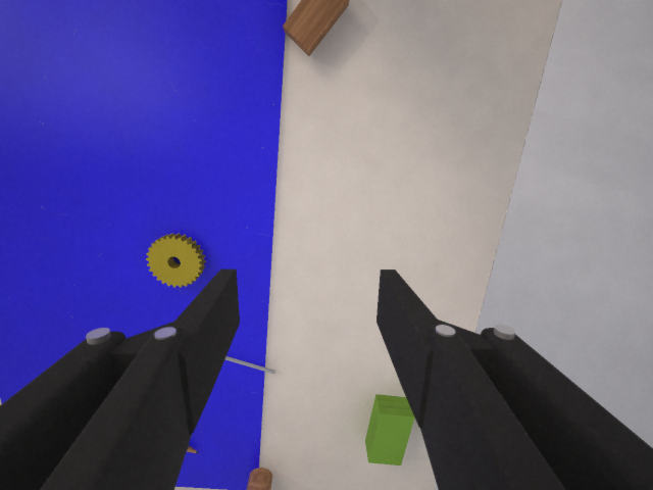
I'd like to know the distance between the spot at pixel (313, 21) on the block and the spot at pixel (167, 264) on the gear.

23.9 centimetres.

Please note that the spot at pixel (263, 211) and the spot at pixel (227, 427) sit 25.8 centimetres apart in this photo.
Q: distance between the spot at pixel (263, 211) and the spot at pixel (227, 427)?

25.8 centimetres.

